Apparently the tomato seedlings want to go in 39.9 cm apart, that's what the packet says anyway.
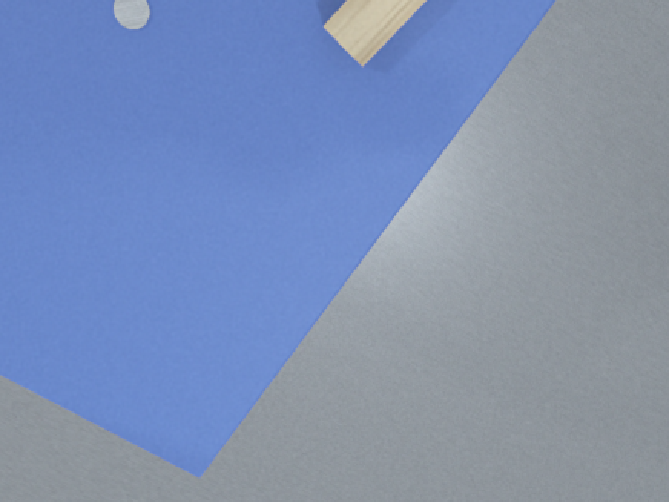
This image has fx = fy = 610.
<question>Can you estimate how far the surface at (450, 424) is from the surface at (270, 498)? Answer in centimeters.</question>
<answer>41.4 cm.</answer>
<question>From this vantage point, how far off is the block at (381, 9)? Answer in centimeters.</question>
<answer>33.4 cm.</answer>
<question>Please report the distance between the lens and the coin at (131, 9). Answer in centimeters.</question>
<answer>34.4 cm.</answer>
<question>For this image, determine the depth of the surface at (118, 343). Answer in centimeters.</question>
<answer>42.6 cm.</answer>
